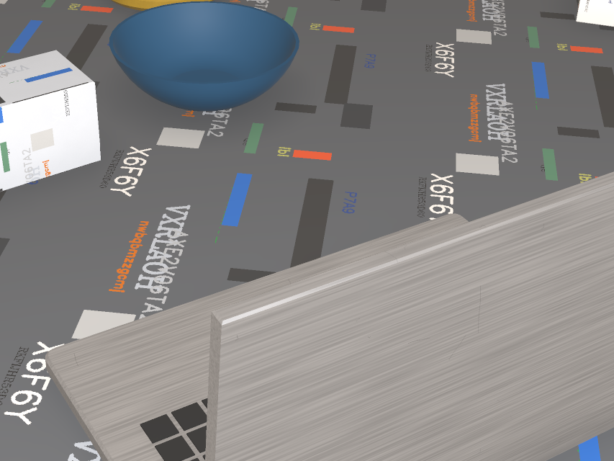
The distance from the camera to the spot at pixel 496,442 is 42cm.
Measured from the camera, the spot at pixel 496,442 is 42cm away.
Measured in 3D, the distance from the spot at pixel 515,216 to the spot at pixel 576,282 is 5.6cm.
